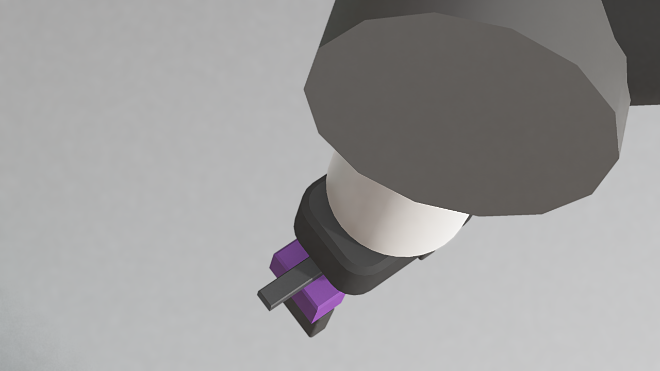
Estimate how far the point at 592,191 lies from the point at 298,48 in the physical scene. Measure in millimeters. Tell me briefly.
Around 1762mm.
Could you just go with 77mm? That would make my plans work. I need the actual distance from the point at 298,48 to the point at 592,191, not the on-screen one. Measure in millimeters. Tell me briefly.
Looks like 1762mm.
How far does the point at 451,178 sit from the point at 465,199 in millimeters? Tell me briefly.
Around 10mm, point to point.
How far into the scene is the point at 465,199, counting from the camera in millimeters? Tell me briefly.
421mm or so.
